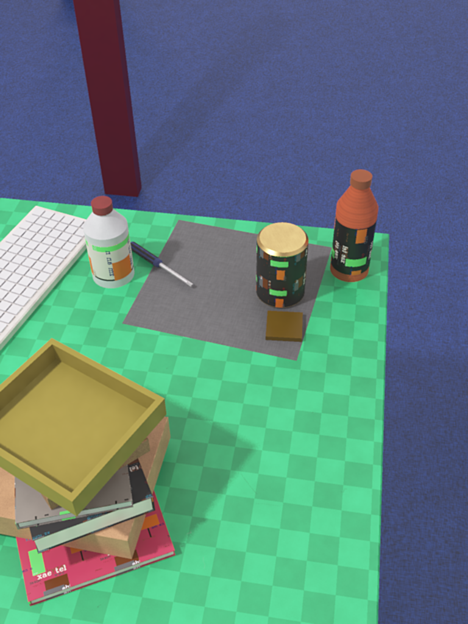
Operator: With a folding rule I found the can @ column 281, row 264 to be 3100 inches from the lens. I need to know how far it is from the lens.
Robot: About 42.3 inches, going by the photo. Is 3100 inches a typo?
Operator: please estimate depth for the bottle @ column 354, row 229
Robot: Approx. 43.5 inches
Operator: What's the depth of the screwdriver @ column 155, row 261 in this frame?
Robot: Approx. 47.2 inches
